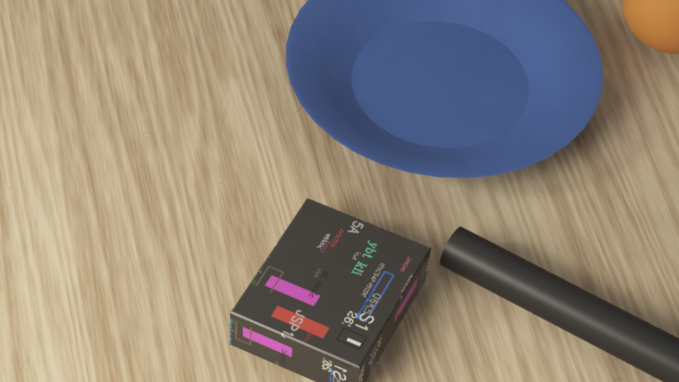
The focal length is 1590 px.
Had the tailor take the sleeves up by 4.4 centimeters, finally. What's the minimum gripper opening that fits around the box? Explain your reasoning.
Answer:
Depth ≈ 86.3 cm
Edge pixels: (261, 266), (398, 325)
Apparent size = √((398 − 261)² + (325 − 266)²) = 149 px
Real size = depth × apparent size / focal length = 86.3 × 149 / 1590 = 8.1 cm
